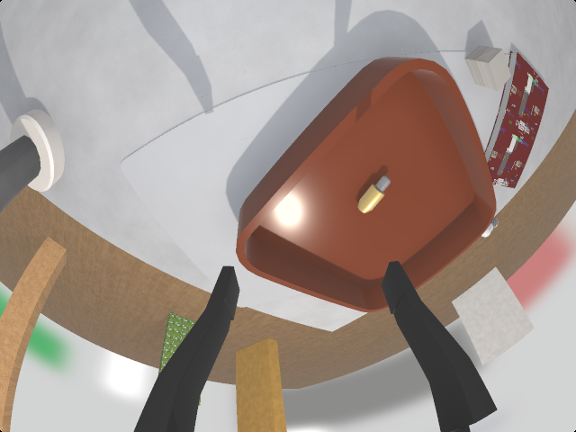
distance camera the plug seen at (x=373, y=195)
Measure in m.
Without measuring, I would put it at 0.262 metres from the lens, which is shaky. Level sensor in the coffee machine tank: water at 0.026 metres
~0.193 metres
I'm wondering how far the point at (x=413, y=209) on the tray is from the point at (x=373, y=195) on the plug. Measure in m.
~0.075 metres
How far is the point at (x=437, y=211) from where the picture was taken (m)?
~0.236 metres
